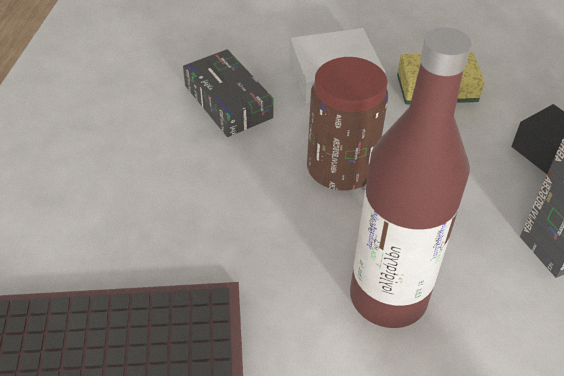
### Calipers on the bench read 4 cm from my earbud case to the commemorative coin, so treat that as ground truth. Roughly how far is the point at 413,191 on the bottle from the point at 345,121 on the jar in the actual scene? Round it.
19 cm

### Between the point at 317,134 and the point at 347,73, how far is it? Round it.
7 cm

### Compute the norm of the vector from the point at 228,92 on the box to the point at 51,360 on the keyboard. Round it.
37 cm

